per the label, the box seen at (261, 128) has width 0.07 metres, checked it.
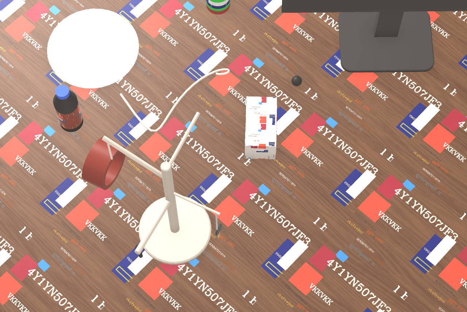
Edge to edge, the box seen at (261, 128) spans 0.07 metres.
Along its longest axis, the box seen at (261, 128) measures 0.14 metres.
